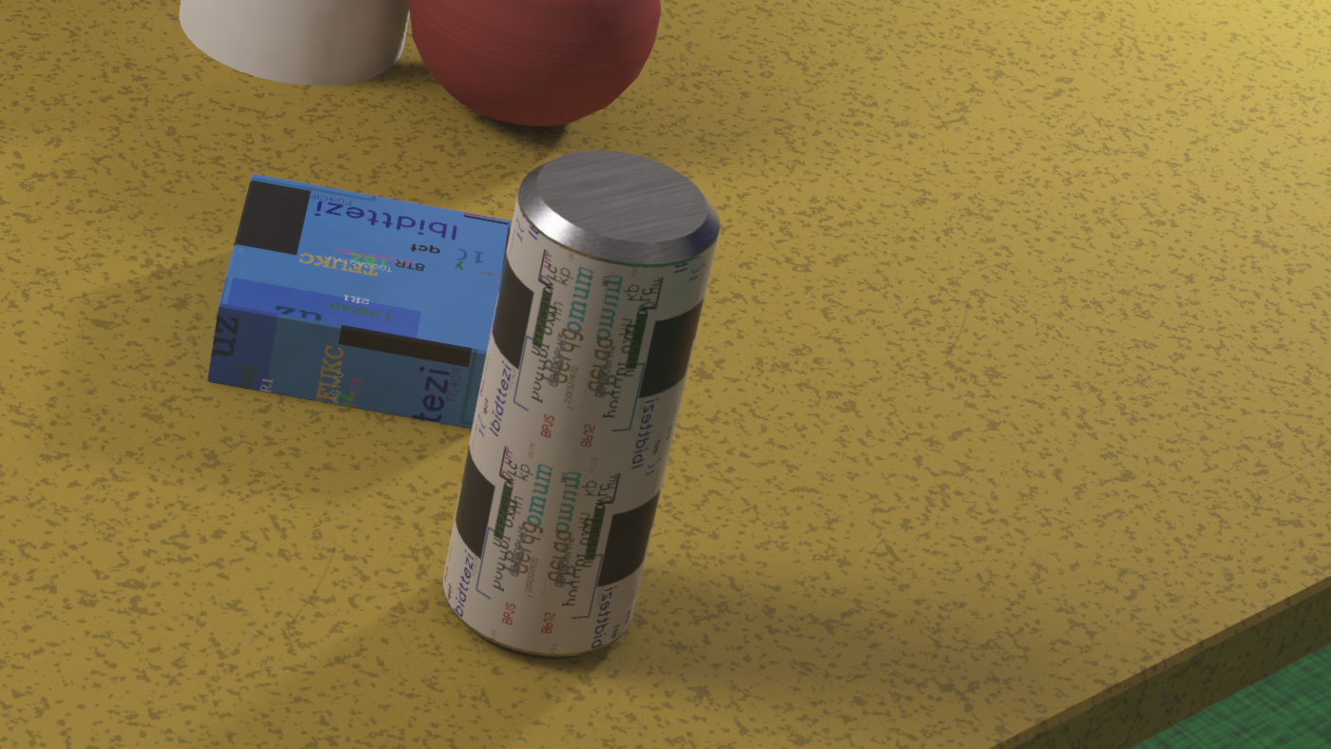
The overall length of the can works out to 5.5 inches.
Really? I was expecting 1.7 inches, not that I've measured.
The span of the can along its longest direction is 5.5 inches.
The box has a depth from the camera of 47.1 inches.
